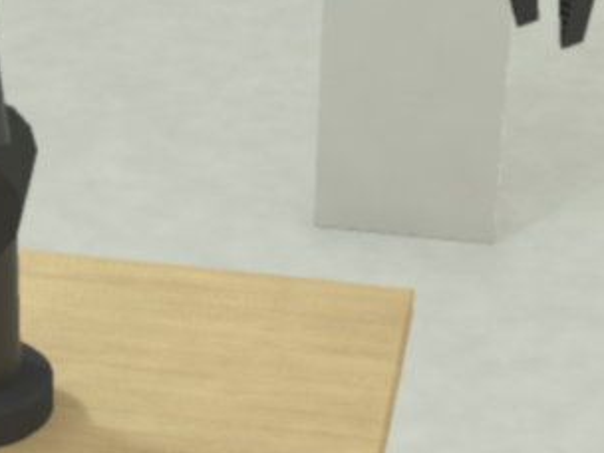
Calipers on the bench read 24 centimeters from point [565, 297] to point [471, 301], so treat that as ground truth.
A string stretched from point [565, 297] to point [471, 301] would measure 24 centimeters.
